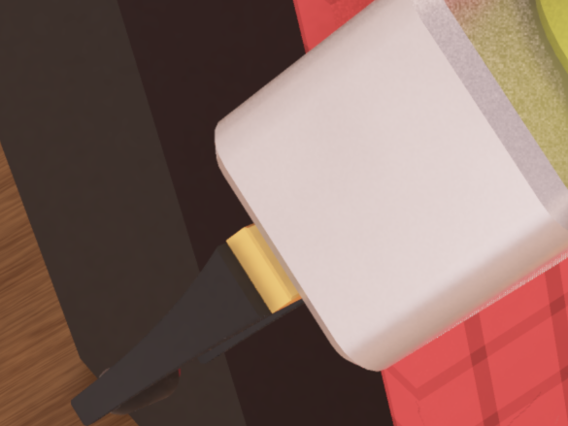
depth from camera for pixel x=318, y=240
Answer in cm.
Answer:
roughly 40.6 centimetres
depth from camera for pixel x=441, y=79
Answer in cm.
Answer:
roughly 38.5 centimetres
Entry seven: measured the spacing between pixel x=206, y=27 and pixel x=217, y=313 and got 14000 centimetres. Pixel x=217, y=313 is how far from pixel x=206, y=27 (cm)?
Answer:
About 101.7 centimetres, going by the photo. Is 14000 centimetres a typo?
